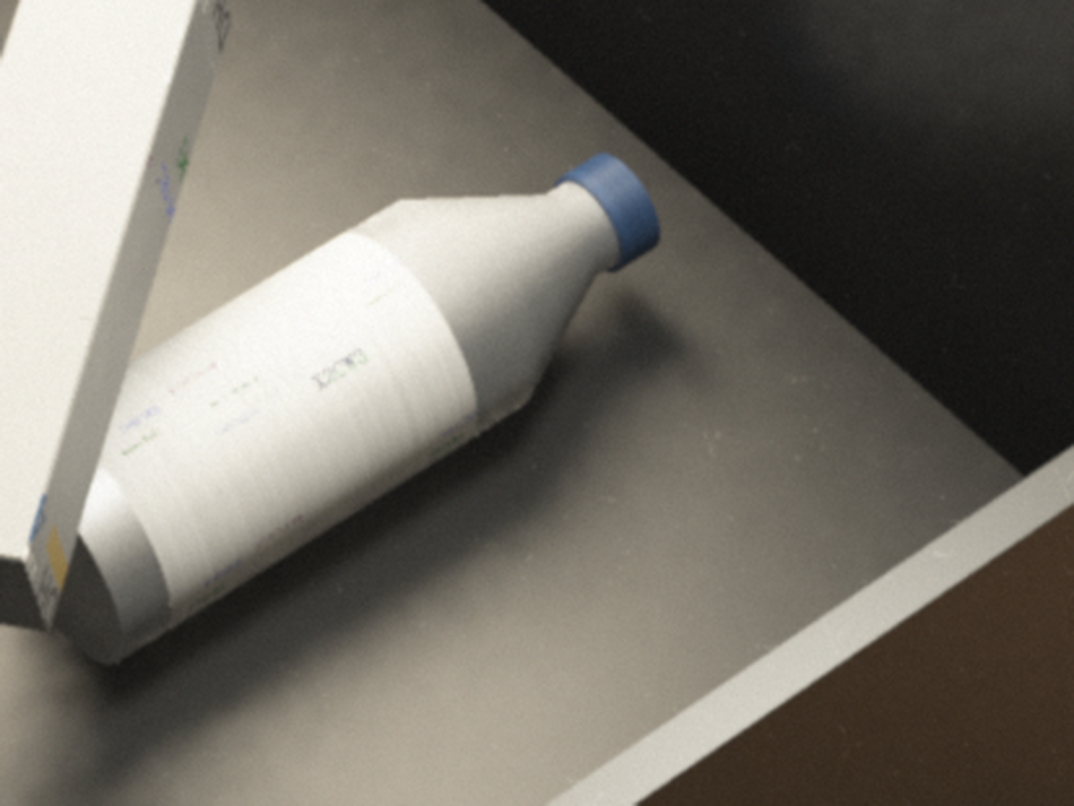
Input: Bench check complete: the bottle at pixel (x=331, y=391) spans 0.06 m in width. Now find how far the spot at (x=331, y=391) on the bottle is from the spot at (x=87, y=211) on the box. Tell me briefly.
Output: It comes to 0.08 m.
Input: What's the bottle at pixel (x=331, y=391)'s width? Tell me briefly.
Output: 0.06 m wide.
